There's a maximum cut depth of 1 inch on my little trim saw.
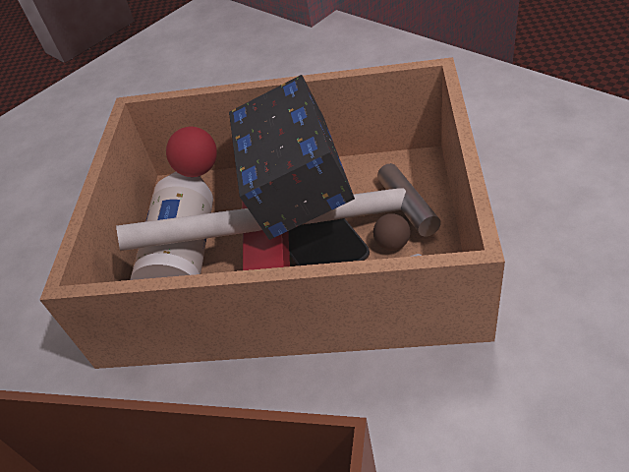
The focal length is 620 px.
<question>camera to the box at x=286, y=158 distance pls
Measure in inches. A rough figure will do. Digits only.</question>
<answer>23</answer>
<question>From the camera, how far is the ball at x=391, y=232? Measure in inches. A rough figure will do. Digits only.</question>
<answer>25</answer>
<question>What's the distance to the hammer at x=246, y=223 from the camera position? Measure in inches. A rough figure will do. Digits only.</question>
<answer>25</answer>
